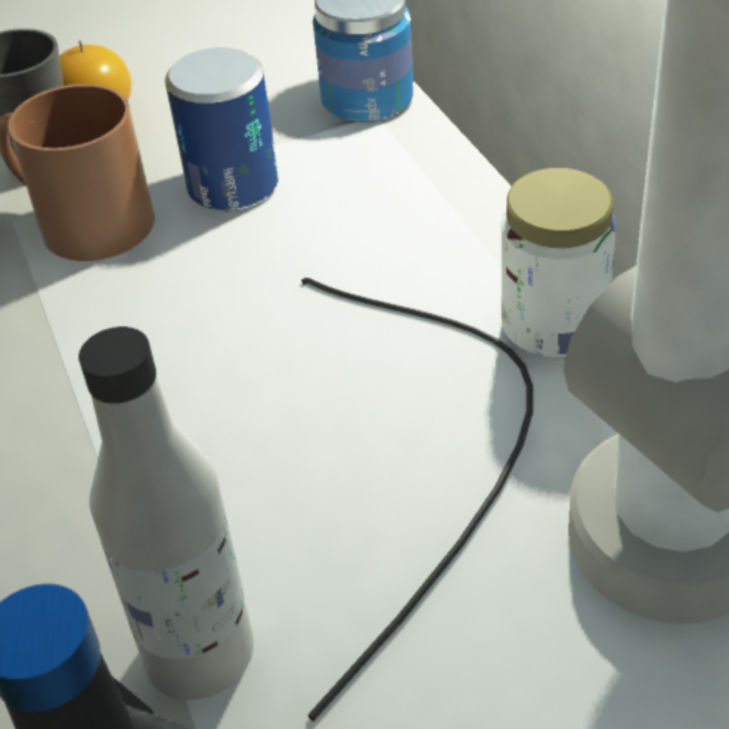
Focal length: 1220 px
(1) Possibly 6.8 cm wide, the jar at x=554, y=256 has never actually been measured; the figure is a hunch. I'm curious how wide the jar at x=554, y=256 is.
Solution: 7.2 cm.
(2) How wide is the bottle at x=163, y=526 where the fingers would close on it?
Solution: 5.8 cm.
